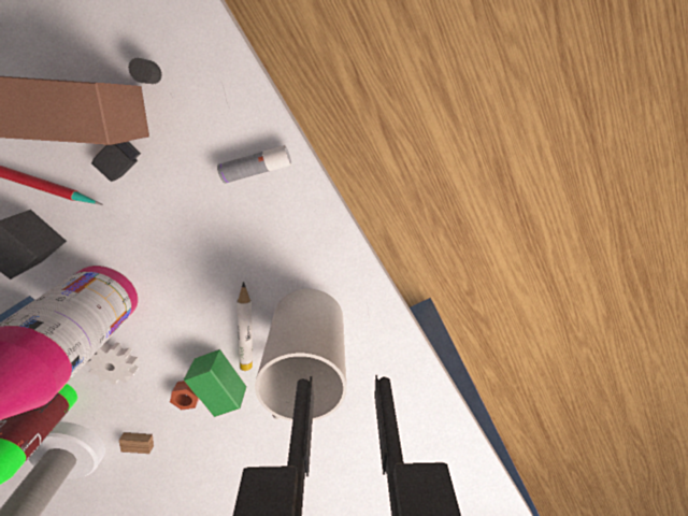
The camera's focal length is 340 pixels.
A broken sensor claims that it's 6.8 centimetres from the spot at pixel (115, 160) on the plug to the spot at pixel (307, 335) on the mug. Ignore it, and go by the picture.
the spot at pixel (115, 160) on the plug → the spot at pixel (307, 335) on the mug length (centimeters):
23.4
